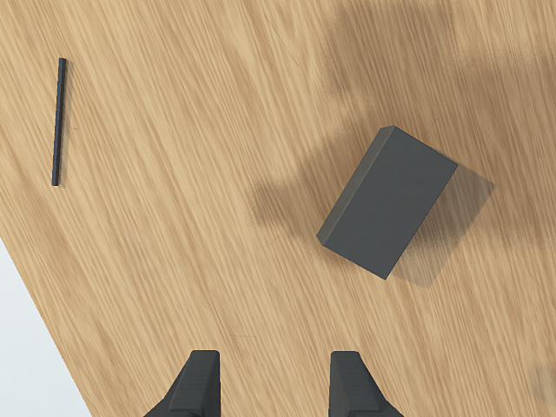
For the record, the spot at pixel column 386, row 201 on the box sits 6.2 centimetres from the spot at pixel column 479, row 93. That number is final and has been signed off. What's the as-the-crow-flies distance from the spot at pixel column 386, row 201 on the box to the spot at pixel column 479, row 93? 6.2 centimetres
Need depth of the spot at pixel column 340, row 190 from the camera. 15.1 centimetres
